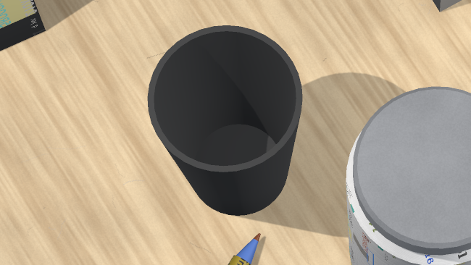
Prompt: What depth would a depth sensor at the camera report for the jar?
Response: 105 cm

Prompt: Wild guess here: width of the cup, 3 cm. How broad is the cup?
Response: 7 cm

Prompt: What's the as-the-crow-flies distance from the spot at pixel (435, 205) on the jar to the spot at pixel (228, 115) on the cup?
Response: 19 cm

